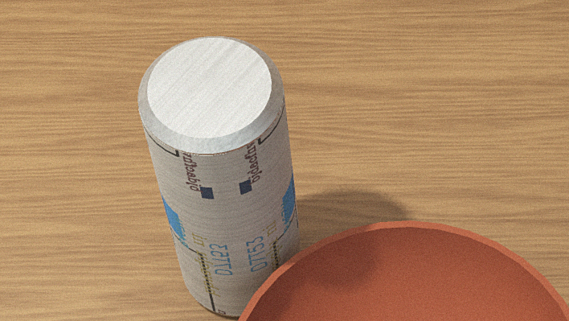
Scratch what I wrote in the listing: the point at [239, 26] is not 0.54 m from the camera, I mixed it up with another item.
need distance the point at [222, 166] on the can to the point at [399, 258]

Roughly 0.114 m.

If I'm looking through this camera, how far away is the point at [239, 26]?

Somewhere near 0.704 m.

